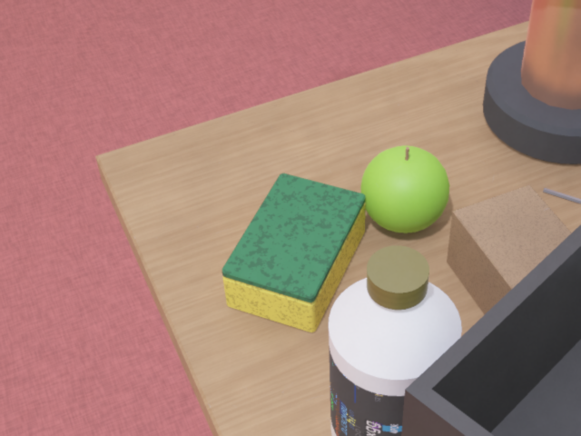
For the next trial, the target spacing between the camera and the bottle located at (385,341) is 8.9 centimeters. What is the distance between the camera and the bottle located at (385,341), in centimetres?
45.8cm.

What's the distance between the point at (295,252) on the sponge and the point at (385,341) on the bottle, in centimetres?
15.8cm.

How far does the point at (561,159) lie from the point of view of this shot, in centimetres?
69.6cm.

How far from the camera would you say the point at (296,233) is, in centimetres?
61.6cm.

